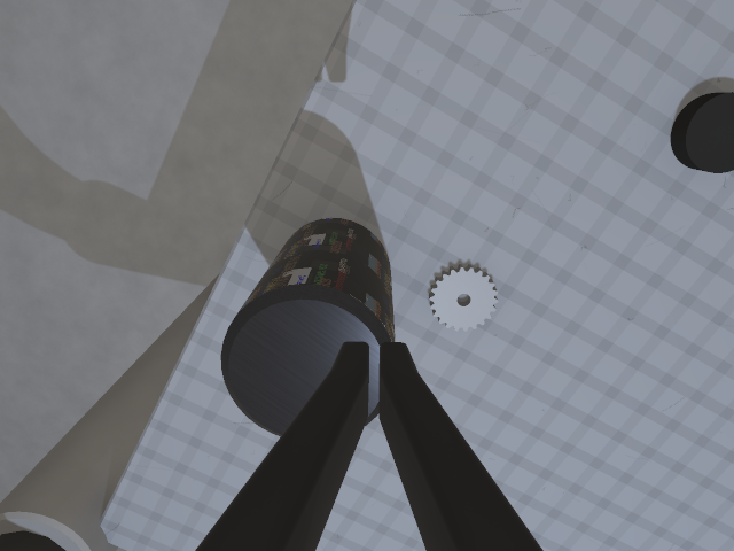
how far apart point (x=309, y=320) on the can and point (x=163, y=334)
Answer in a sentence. It comes to 0.5 metres.
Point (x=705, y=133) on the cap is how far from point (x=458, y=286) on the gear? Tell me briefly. Approximately 0.147 metres.
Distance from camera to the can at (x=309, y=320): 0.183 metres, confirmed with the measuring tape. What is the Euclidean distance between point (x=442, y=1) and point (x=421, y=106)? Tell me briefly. 0.051 metres
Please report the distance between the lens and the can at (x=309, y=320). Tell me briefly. 0.183 metres, going by the figure you gave.
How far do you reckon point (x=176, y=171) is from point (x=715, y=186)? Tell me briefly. 0.839 metres
